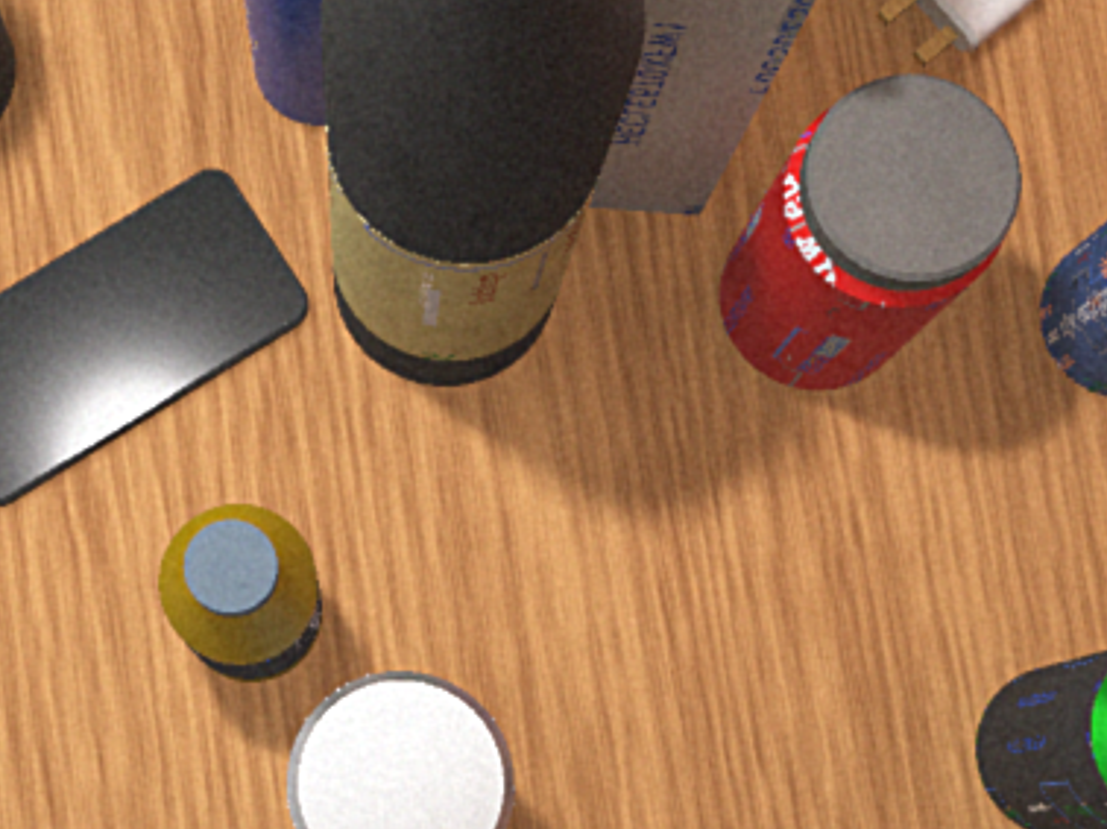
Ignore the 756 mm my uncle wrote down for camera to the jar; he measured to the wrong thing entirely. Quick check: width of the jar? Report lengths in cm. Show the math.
Depth ≈ 61.2 cm
Edges: (789, 155), (942, 309)
Span in the image = √((942 − 789)² + (309 − 155)²) = 217 px
Focal length ≈ 1860 px
Physical span = depth × span in the image / focal length = 61.2 × 217 / 1860 = 7.1 cm
